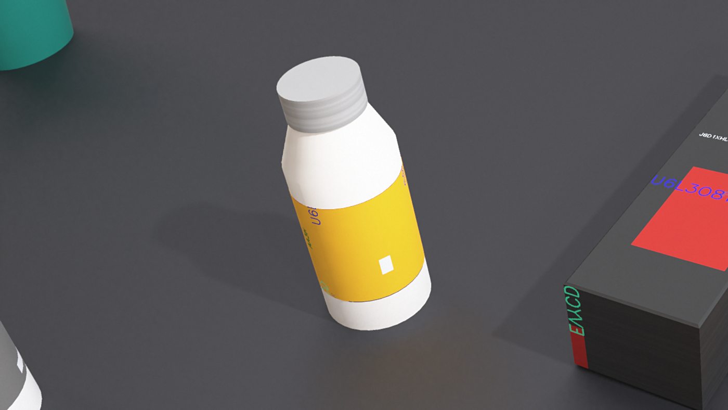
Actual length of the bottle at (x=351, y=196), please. About 10.8 cm
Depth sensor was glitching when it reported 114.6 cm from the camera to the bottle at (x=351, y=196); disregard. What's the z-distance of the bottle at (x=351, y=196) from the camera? About 36.3 cm
